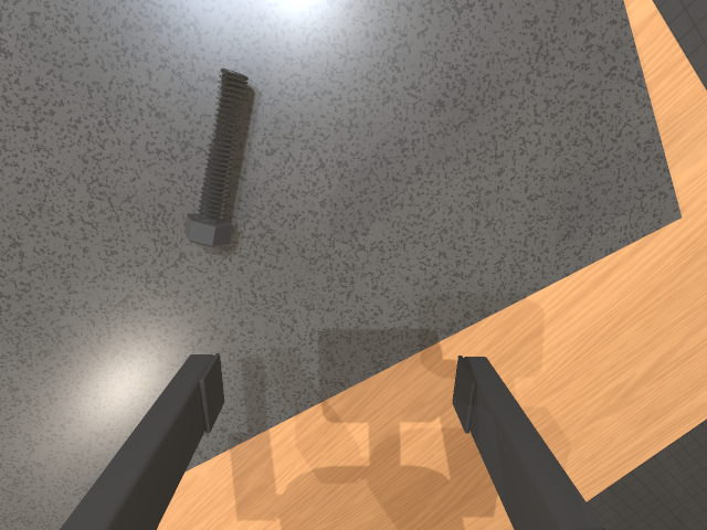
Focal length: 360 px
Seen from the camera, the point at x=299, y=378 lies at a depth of 20.9 cm.
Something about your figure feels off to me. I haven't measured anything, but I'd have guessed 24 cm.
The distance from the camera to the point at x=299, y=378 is 20.9 cm.
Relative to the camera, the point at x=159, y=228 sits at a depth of 17.9 cm.
